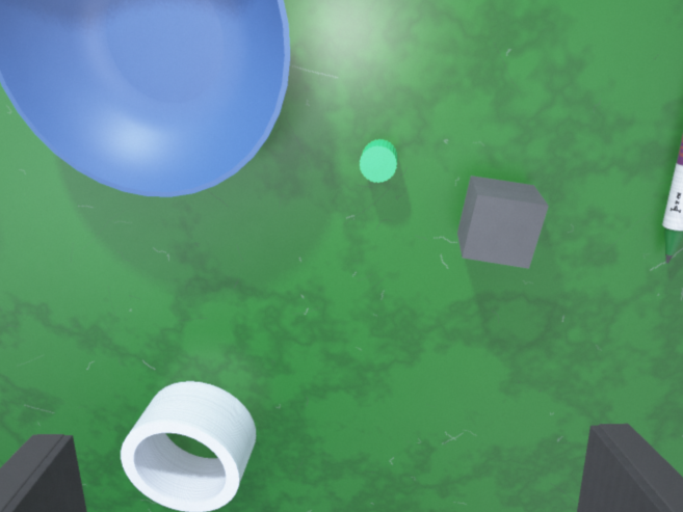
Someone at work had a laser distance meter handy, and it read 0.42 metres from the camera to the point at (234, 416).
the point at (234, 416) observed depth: 0.42 metres
